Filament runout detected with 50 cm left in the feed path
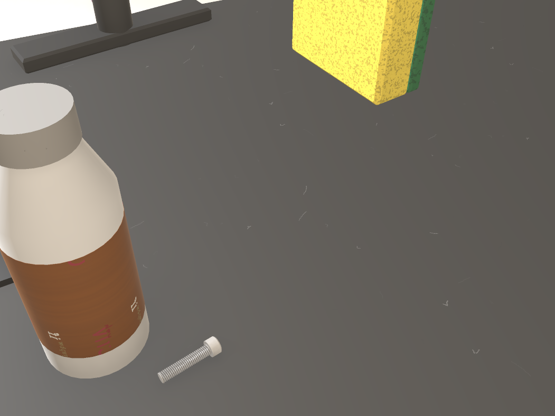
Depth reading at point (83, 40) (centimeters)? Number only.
44.9
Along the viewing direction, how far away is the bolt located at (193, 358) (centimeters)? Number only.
24.7
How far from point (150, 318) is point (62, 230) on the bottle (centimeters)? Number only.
9
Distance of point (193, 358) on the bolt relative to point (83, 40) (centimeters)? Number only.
30.1
